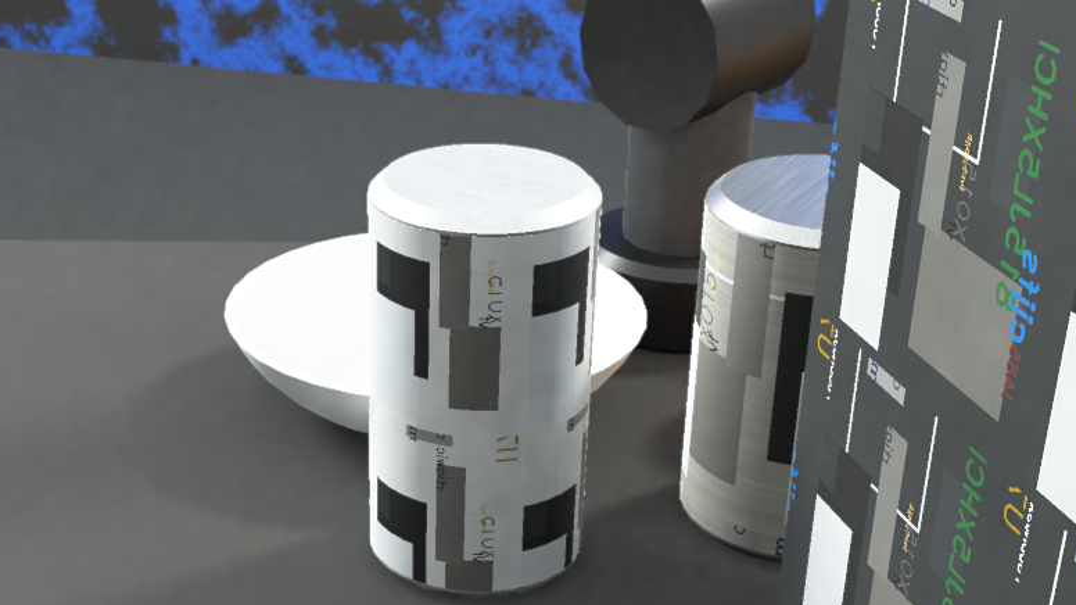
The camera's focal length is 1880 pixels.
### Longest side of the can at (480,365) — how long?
133mm

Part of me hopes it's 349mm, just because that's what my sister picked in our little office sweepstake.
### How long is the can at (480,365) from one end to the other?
133mm

